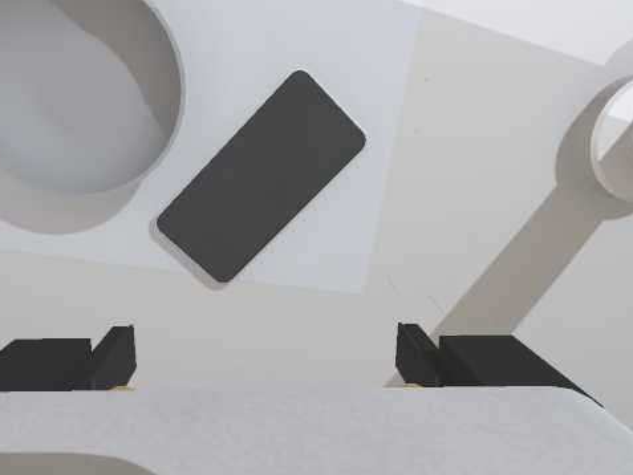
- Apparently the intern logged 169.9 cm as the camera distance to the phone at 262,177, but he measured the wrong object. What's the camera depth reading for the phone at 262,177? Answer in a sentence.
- The depth is 30 cm.
